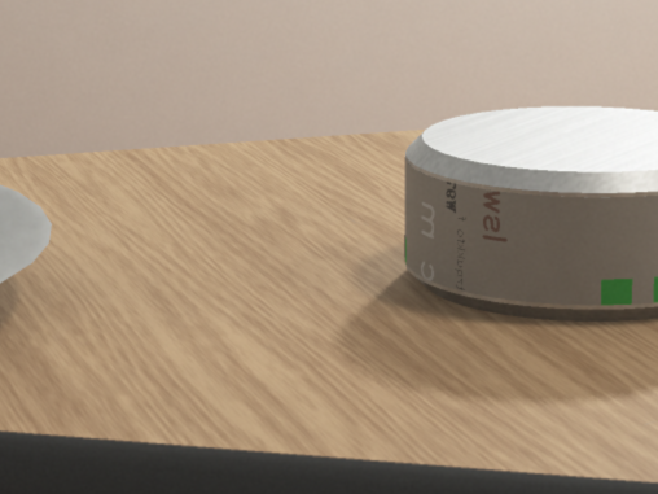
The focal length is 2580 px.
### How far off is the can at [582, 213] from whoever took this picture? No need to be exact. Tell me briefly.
Close to 23 in.

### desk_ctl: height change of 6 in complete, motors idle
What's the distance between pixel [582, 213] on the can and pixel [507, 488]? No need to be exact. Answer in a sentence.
It comes to 7 in.

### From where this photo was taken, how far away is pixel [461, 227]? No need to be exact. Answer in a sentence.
It's roughly 23 in from the lens.

